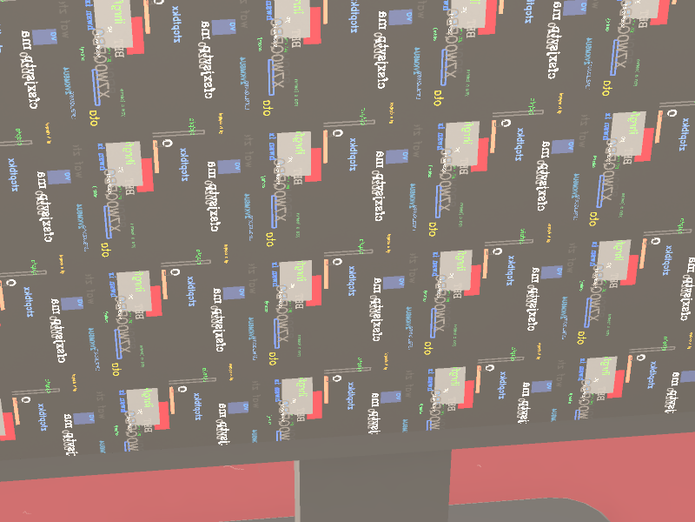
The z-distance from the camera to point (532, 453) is 96.3 cm.
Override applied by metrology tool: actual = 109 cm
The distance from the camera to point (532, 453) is 109 cm.
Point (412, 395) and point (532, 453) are 24.5 cm apart.
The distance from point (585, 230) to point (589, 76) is 7.1 cm.
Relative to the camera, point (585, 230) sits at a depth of 81.1 cm.
